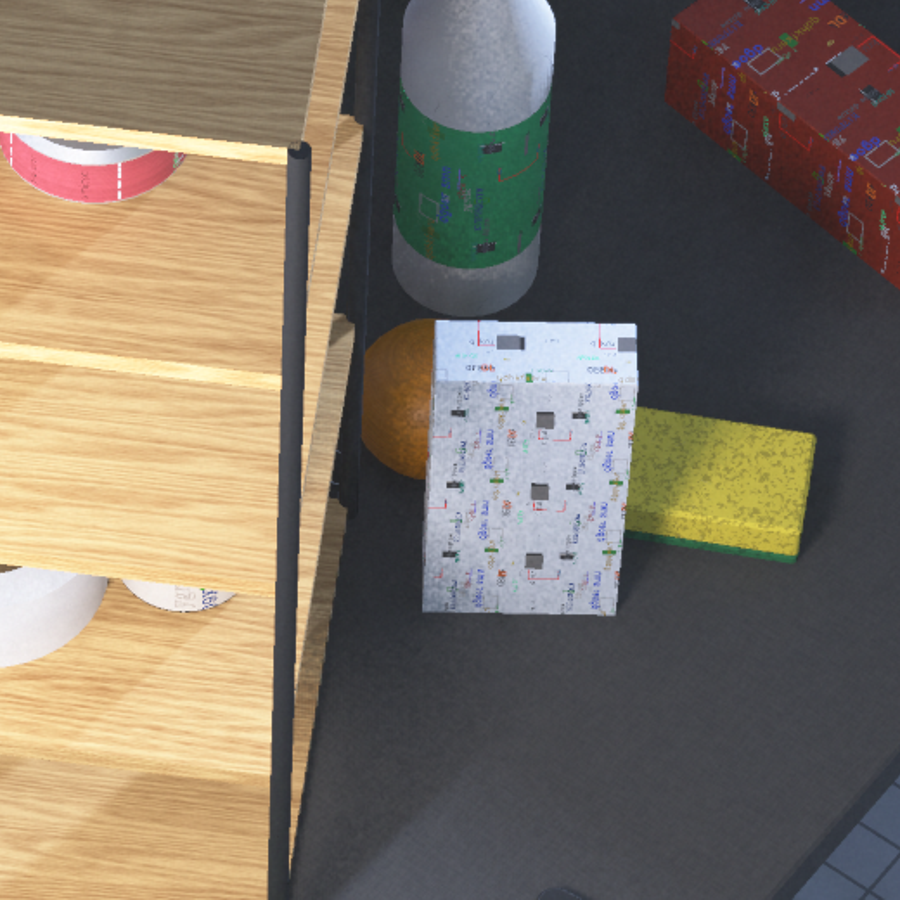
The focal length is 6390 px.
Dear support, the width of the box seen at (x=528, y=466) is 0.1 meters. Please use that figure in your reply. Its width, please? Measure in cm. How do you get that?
Actual size = 10.0 cm (given)
There's nothing to calculate: the width is 10.0 cm.
